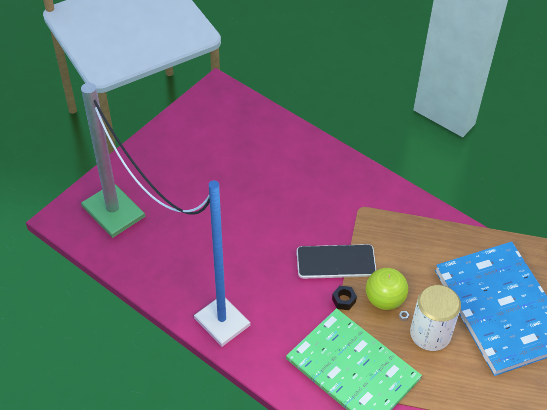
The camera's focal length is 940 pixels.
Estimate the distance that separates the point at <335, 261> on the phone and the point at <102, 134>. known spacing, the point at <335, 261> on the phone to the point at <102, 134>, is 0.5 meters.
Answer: 0.5 meters.
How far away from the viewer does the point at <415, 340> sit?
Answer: ~1.69 meters.
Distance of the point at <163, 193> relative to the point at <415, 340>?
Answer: ~0.59 meters.
